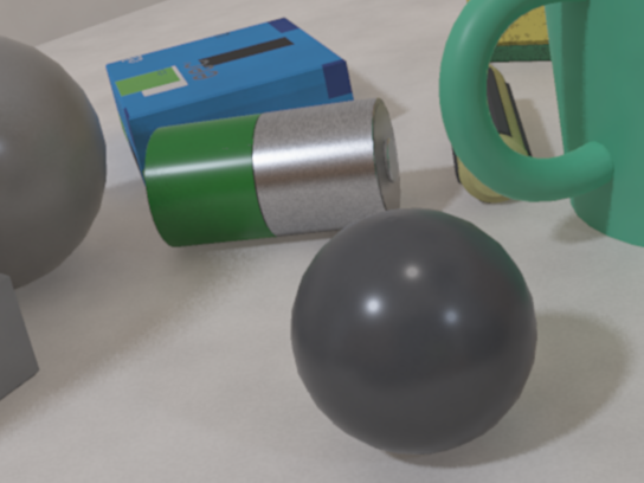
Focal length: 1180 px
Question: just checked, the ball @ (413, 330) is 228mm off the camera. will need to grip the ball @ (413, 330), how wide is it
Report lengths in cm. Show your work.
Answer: Depth ≈ 22.8 cm (given)
Edges: (290, 331), (536, 331)
Apparent size = 536 − 290 = 246 px
Physical size = depth × apparent size / focal length = 22.8 × 246 / 1180 = 4.8 cm
